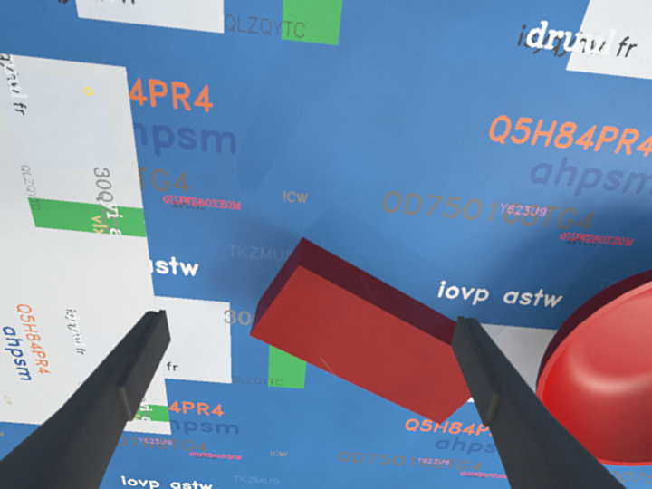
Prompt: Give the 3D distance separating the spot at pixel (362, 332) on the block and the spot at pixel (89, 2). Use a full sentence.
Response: The vector from the spot at pixel (362, 332) on the block to the spot at pixel (89, 2) has a length of 16.2 centimeters.

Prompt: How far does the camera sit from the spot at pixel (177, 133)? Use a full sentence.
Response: The camera is separated from the spot at pixel (177, 133) by 16.5 centimeters.

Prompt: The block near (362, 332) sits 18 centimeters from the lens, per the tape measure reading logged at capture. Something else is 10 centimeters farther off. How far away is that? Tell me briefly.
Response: Going by the figure you gave, it's 28 centimeters.

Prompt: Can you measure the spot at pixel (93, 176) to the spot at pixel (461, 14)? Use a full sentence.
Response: The distance from the spot at pixel (93, 176) to the spot at pixel (461, 14) is 15.6 centimeters.

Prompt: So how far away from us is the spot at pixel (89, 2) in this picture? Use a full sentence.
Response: The camera sees the spot at pixel (89, 2) at a depth of 14.2 centimeters.

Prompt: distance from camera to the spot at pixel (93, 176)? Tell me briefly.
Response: The depth of the spot at pixel (93, 176) is 17.2 centimeters.

